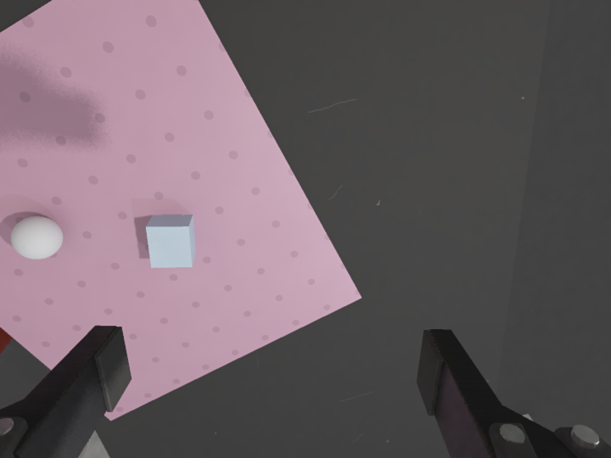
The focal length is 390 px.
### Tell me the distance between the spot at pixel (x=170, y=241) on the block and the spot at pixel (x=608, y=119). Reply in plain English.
The Euclidean distance from the spot at pixel (x=170, y=241) on the block to the spot at pixel (x=608, y=119) measures 165.8 centimetres.

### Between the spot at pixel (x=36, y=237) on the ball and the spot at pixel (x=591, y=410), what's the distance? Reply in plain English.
The spot at pixel (x=36, y=237) on the ball and the spot at pixel (x=591, y=410) are 272.9 centimetres apart.

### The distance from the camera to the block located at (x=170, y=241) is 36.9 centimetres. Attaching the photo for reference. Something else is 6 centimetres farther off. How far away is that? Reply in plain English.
That would be 42.9 centimetres.

